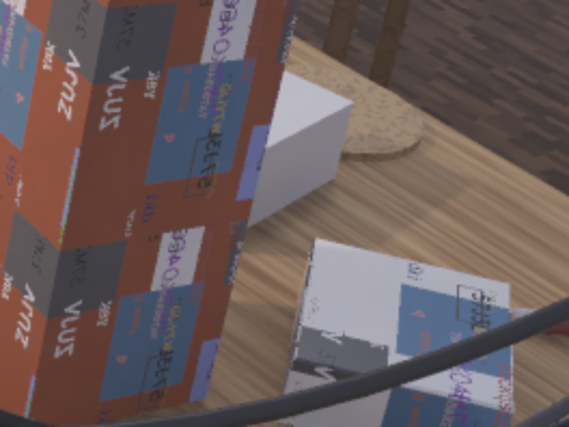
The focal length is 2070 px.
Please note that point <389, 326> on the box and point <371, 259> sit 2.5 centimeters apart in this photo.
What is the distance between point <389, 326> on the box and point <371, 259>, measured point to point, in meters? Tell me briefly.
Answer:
From what you told me, 0.025 m.
